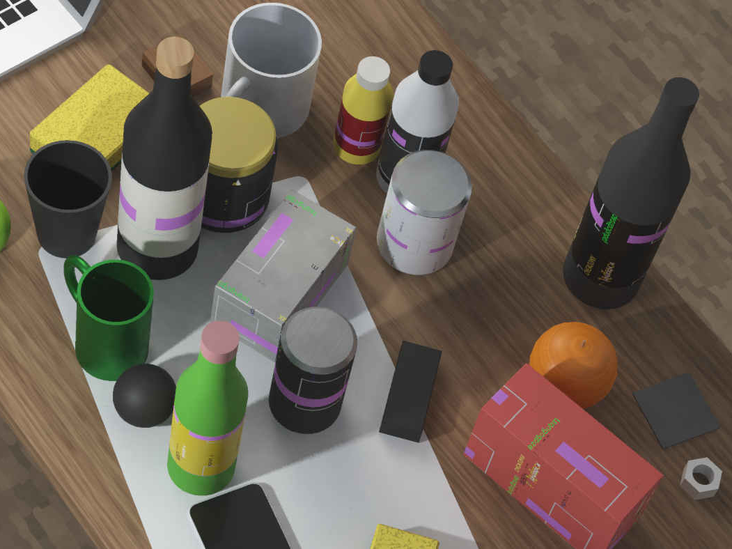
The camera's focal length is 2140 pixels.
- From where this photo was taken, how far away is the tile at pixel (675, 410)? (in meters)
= 1.98
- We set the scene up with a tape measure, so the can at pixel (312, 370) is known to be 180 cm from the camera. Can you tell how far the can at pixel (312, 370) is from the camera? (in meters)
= 1.8
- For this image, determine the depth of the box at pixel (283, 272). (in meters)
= 1.91
